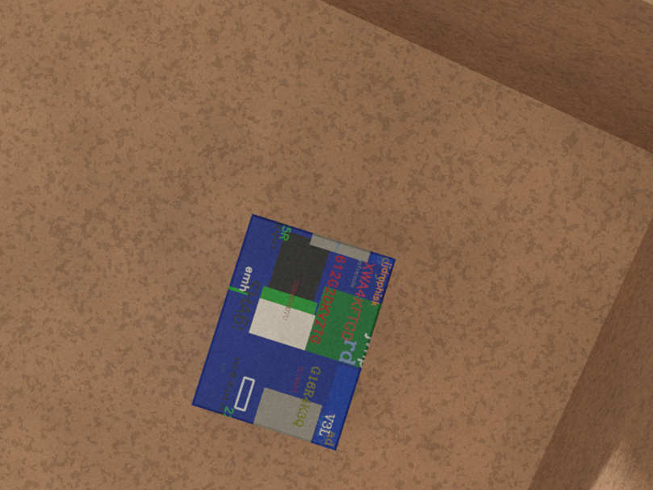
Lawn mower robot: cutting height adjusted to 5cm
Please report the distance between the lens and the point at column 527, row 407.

About 53.7cm

